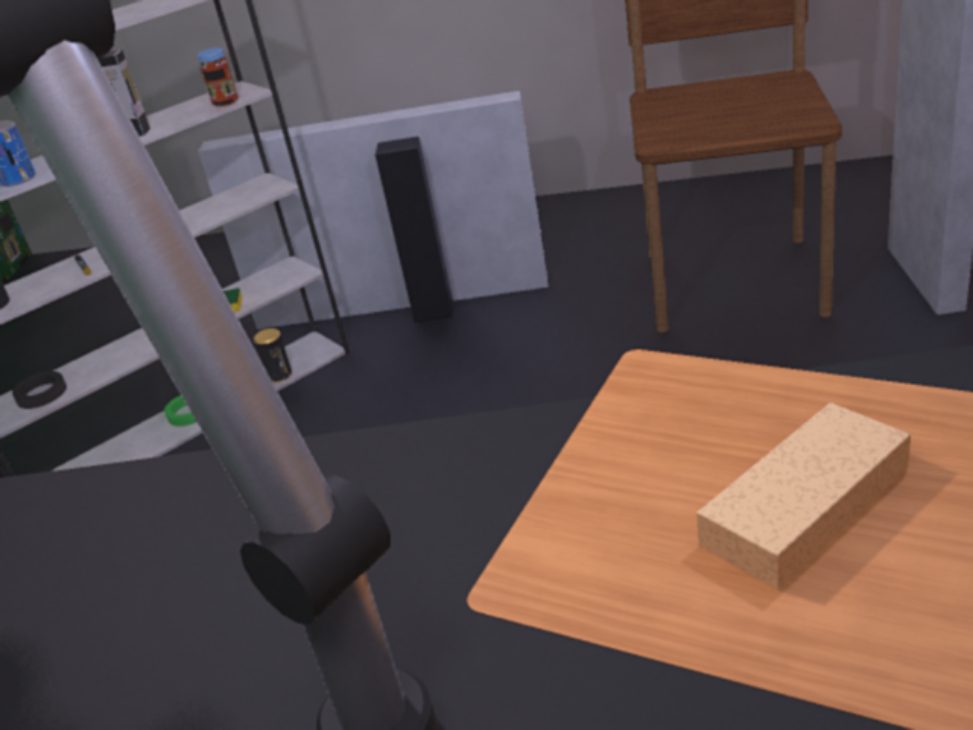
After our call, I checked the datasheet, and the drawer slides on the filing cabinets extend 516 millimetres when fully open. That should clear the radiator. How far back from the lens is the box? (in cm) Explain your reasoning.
Real size ≈ 7.3 cm
Opposite edges: (770, 452), (840, 528)
Apparent size = √((840 − 770)² + (528 − 452)²) = 103 px
Focal length ≈ 1020 px
Distance from the camera = focal length × real size ÷ apparent size = 1020 × 7.3 ÷ 103 = 72.3 cm
